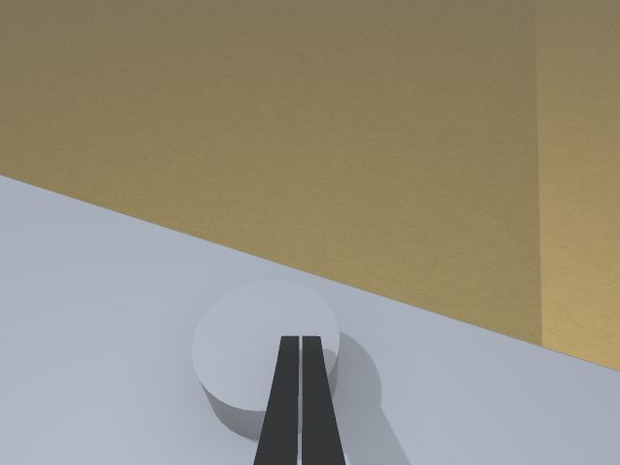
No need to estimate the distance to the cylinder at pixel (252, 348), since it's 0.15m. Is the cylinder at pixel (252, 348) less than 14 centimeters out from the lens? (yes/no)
no

